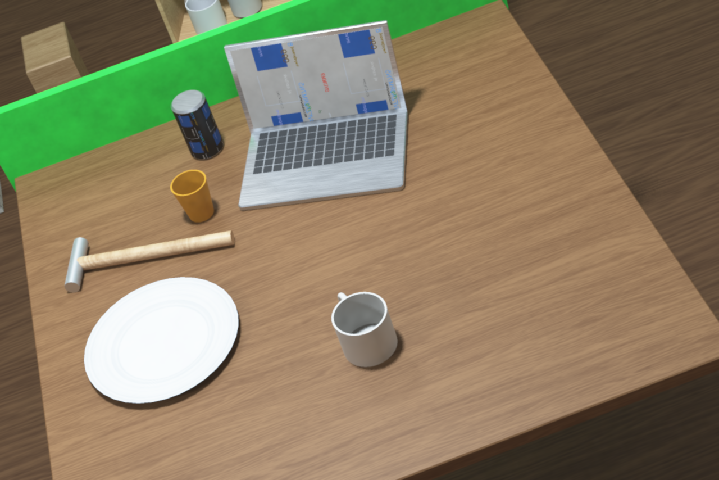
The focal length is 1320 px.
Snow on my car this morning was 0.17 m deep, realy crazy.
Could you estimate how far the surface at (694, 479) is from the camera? 2.79 m
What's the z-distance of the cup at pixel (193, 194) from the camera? 2.31 m
